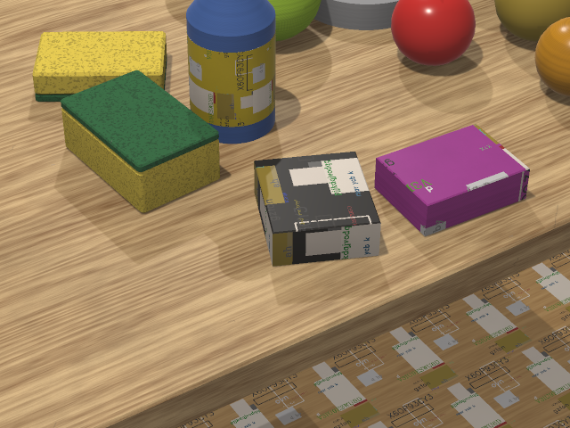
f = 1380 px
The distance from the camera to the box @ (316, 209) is 35 inches.
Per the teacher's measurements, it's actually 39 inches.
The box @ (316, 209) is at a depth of 39 inches.
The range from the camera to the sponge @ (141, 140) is 41 inches.
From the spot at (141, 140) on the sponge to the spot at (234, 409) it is 53 inches.
